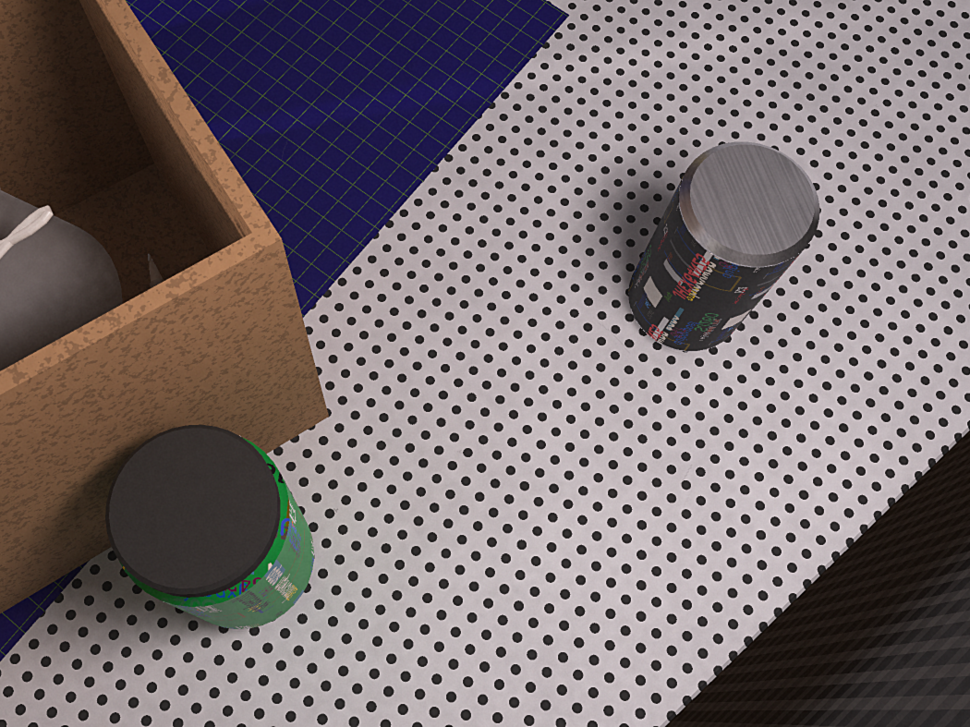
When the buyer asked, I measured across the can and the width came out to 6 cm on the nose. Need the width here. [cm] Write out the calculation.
Physical span = 6.0 cm (from the question)
No estimate is needed, so the answer is 6.0 cm.
